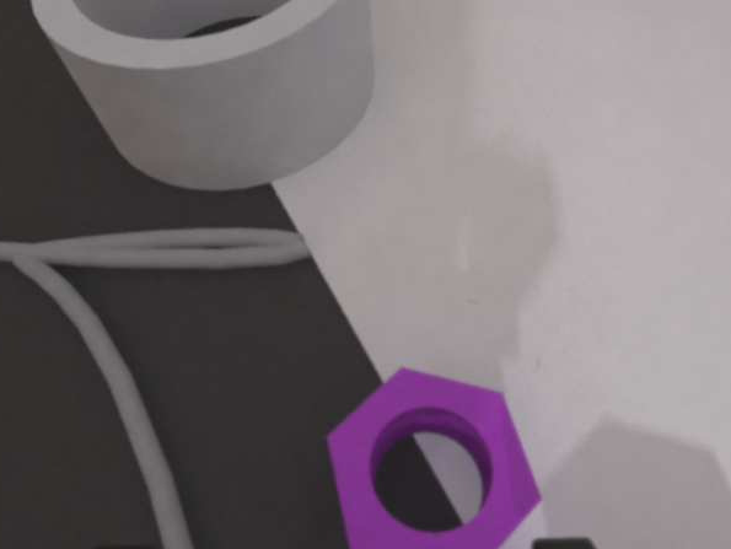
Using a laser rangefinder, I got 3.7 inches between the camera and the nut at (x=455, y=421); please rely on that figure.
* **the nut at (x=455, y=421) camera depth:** 3.7 inches.
